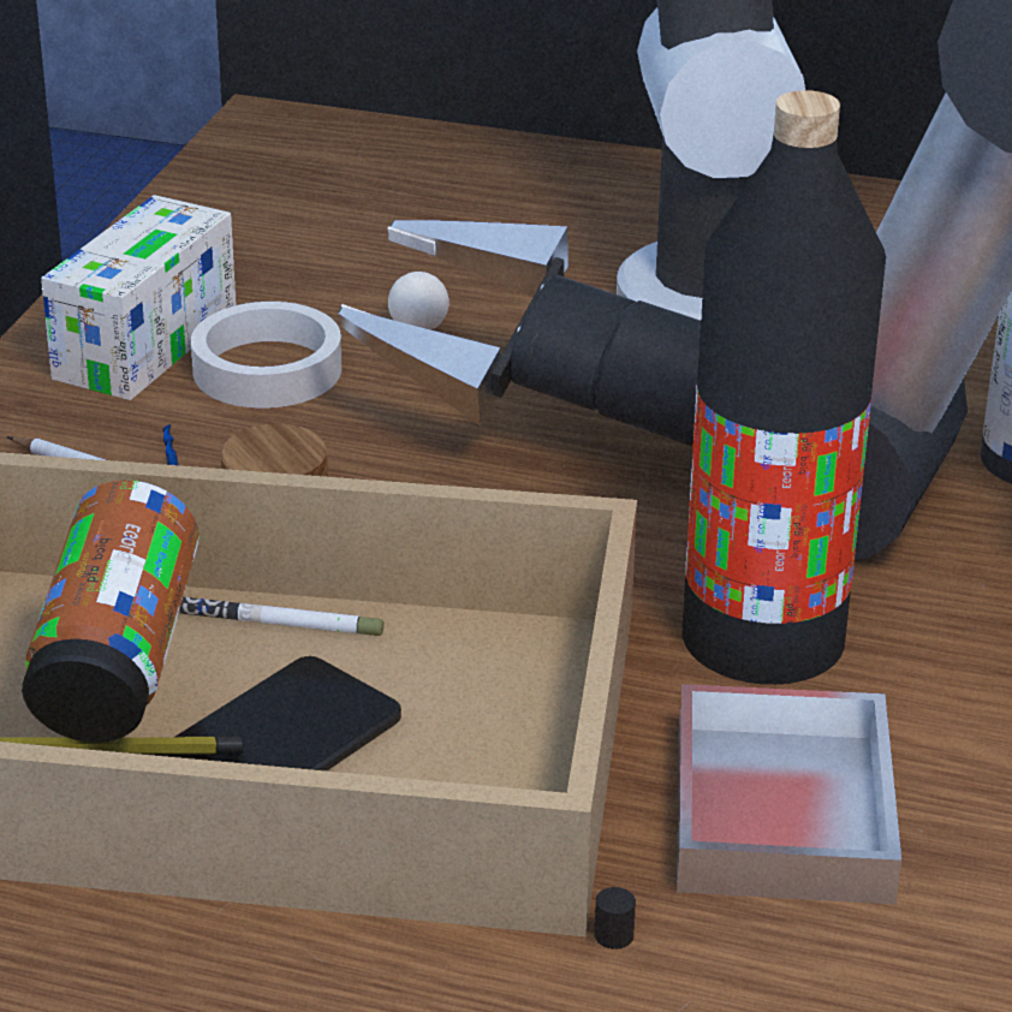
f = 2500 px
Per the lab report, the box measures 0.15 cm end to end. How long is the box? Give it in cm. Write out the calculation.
0.15 cm can't be right, so I'll go by the picture.
Depth ~ 160.1 cm
Opposite edges: (50, 364), (231, 231)
Size in pixels = sqrt((231 - 50)**2 + (364 - 231)**2) = 225 px
Real size = depth * size in pixels / focal length = 160.1 * 225 / 2500 = 14.4 cm
